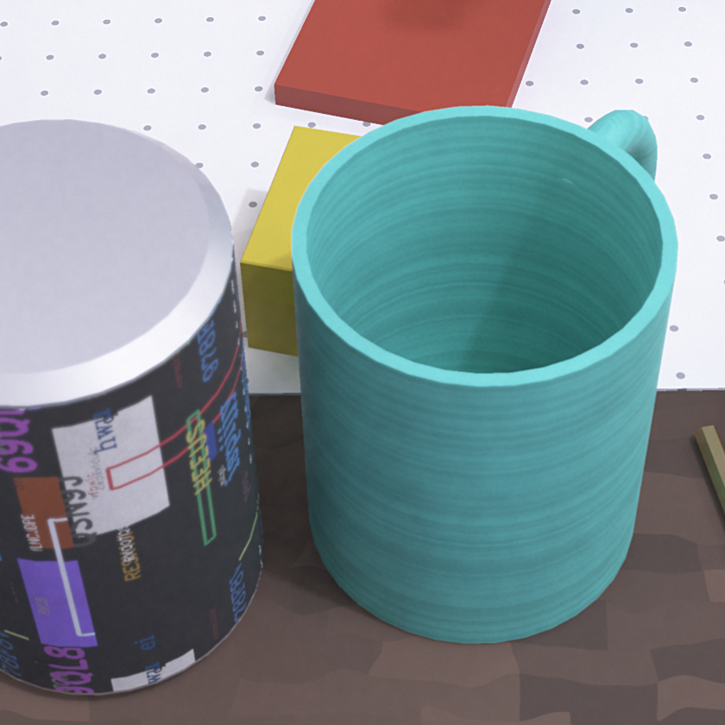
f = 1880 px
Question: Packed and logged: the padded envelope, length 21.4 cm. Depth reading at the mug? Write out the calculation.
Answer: True size ≈ 11.8 cm
Endpoints: (485, 106), (485, 642)
Size in pixels = 642 − 106 = 536 px
Distance = focal length × true size / size in pixels = 1880 × 11.8 / 536 = 41.4 cm
